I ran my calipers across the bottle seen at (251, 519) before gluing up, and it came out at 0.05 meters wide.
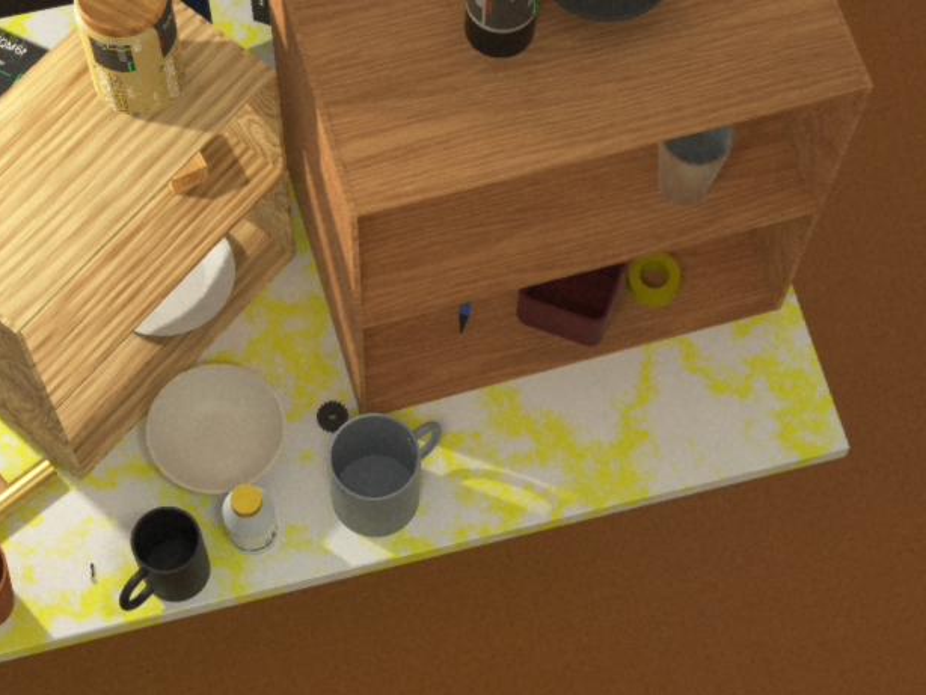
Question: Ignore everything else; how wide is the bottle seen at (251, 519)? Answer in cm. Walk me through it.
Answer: True size = 5.0 cm, as given
Answer: 5.0 cm
